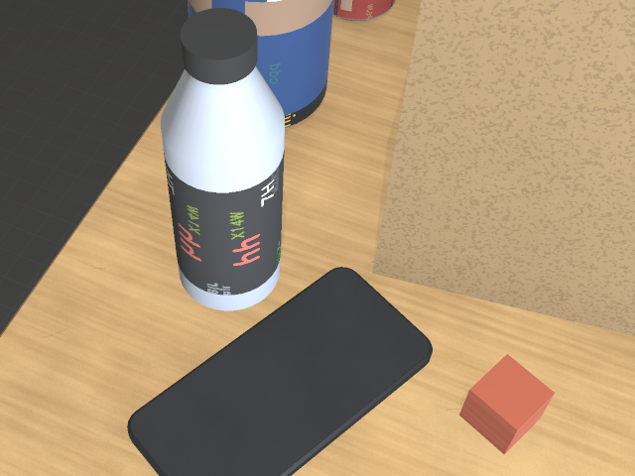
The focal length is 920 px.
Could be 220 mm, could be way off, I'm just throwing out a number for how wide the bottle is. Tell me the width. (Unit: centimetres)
~5.1 centimeters.
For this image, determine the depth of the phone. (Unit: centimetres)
~44 centimeters.
